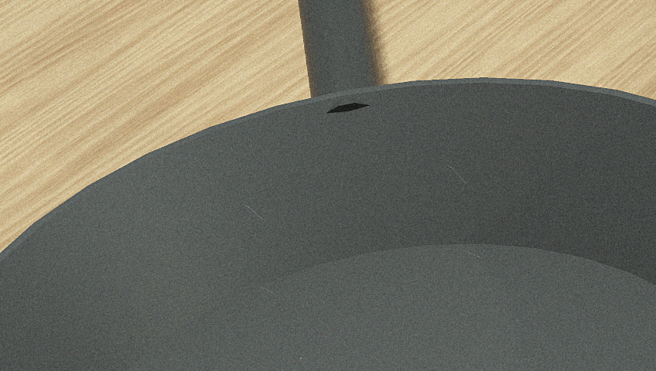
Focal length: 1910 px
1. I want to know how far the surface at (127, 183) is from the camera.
roughly 55.4 cm
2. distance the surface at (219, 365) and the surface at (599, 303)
roughly 10.7 cm
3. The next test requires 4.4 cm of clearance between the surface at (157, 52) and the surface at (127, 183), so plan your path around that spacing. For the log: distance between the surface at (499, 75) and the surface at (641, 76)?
roughly 4.9 cm
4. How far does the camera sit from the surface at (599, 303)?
roughly 53.1 cm
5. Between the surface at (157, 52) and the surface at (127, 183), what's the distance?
roughly 16.5 cm
